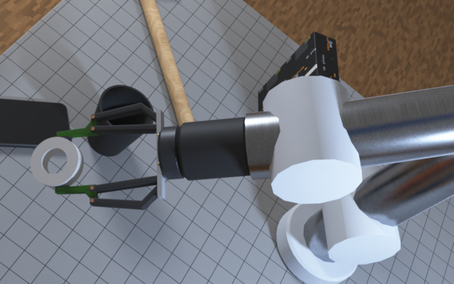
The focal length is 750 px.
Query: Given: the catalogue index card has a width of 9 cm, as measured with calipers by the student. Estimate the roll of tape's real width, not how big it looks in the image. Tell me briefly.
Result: Approximately 6 cm.
